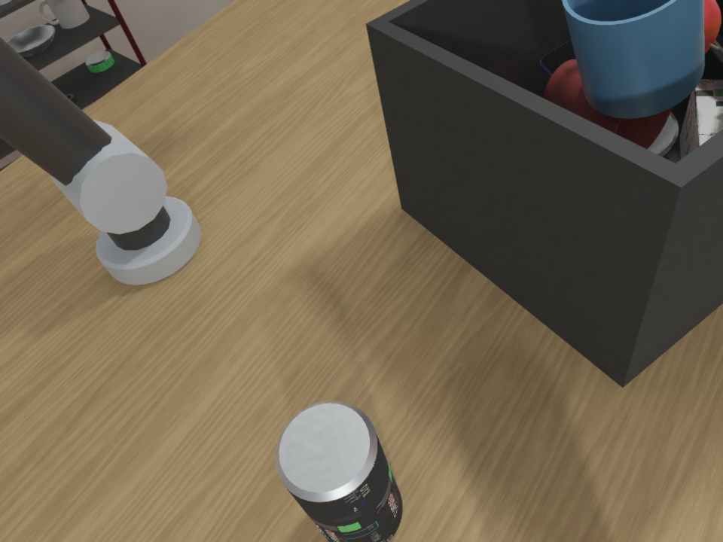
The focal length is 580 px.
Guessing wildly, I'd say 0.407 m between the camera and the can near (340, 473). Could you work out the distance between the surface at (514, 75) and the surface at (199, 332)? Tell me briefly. The surface at (514, 75) and the surface at (199, 332) are 0.428 m apart.
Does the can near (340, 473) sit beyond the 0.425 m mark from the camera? No
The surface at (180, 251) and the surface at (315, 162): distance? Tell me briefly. Straight-line distance, the surface at (180, 251) to the surface at (315, 162): 0.208 m.
